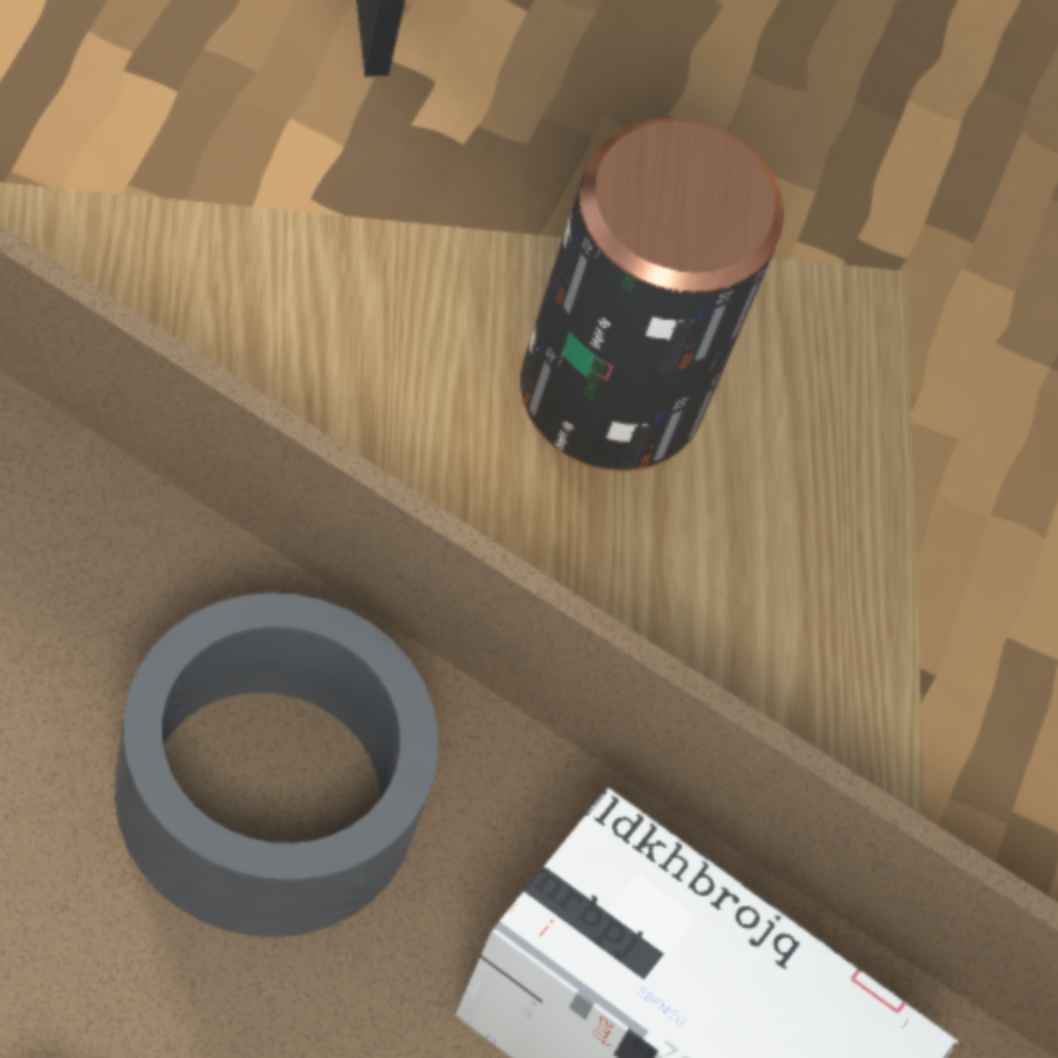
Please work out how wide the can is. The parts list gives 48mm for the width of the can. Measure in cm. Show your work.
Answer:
Physical size = 4.8 cm (from the question)
There's nothing to calculate: the width is 4.8 cm.
